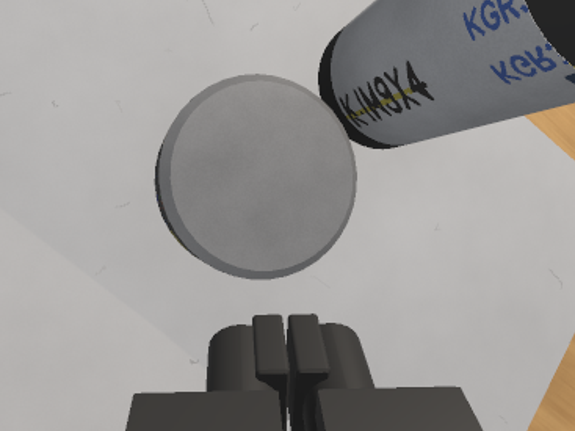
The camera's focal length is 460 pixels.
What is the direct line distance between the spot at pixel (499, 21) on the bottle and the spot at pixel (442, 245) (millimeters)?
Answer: 147mm
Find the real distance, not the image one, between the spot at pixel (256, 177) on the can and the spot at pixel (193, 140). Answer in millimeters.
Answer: 29mm
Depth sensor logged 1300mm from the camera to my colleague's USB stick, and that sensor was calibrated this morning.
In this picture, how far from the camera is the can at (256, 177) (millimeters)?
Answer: 185mm
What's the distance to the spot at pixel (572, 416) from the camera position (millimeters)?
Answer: 285mm
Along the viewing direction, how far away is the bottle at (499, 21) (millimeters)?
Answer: 129mm
